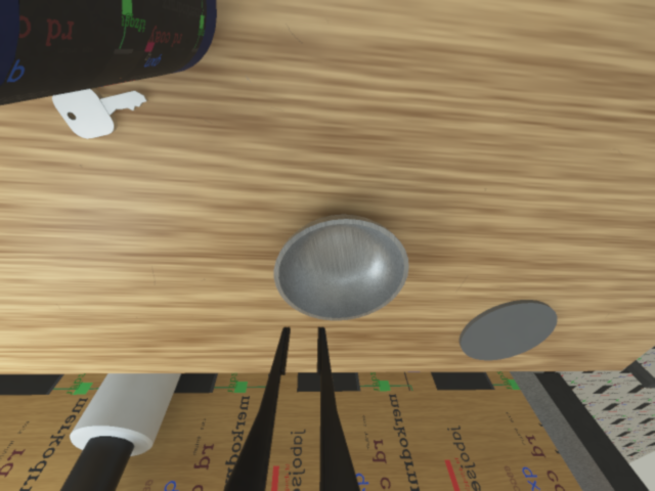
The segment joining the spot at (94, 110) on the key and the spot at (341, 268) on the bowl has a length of 6.7 inches.
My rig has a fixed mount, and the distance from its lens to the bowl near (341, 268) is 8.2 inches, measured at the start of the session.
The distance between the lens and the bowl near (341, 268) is 8.2 inches.
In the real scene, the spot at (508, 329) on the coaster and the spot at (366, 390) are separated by 11.4 inches, point to point.
